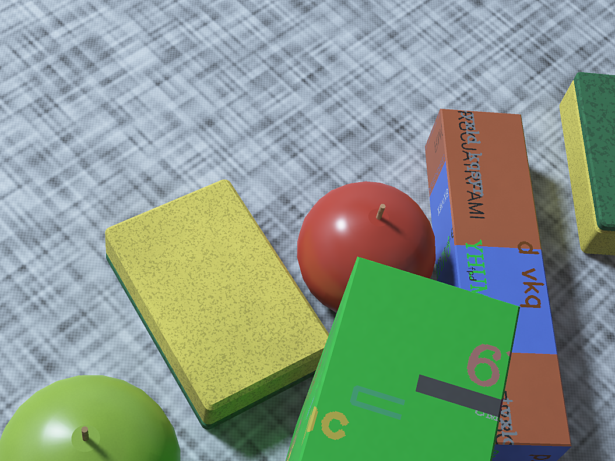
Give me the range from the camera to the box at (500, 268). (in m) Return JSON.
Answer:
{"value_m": 0.531}
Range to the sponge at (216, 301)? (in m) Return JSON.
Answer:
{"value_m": 0.511}
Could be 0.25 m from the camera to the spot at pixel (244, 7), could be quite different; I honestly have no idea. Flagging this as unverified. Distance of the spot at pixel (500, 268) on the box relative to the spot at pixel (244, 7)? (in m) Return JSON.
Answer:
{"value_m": 0.234}
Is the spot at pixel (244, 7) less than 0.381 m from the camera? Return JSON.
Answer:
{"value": false}
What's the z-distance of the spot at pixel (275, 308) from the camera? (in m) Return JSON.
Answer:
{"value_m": 0.514}
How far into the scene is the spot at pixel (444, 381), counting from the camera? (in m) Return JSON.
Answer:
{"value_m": 0.351}
